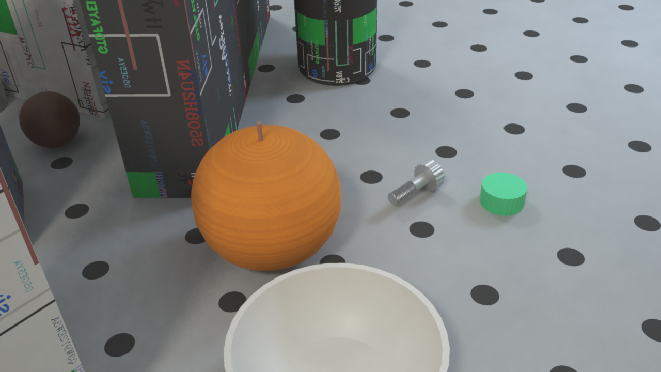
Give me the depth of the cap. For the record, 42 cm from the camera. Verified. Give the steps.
Distance ~ 42.0 cm (given)
Answer: 42.0 cm
